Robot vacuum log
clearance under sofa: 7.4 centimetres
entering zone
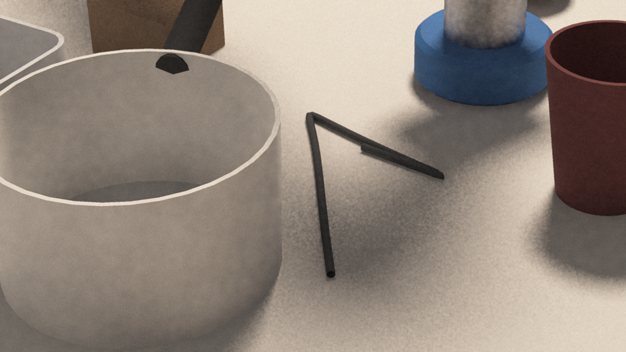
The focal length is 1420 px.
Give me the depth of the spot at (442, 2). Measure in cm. 111.7 cm
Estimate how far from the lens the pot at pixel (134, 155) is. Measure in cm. 89.1 cm
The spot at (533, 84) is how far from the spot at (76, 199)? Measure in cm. 32.2 cm
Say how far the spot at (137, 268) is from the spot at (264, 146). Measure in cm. 9.4 cm
